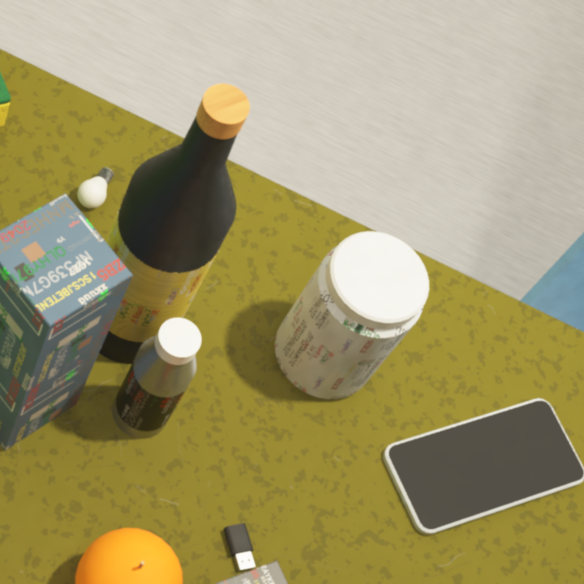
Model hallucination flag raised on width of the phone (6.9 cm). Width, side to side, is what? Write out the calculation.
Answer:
Depth: about 119.7 cm
Edges: (469, 419), (499, 511)
Size in pixels = sqrt((499 - 469)^2 + (511 - 419)^2) = 97 px
Focal length: about 1530 px
Actual size = depth * size in pixels / focal length = 119.7 * 97 / 1530 = 7.6 cm
